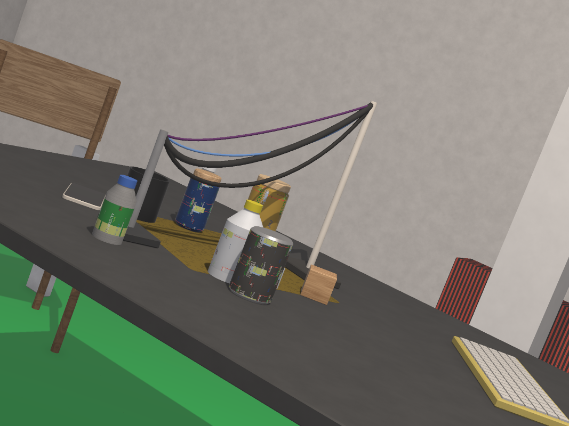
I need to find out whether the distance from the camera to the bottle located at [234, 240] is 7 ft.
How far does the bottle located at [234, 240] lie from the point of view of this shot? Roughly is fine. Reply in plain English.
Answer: I'd say 5 ft.
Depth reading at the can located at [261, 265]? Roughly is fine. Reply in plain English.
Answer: About 5 ft.
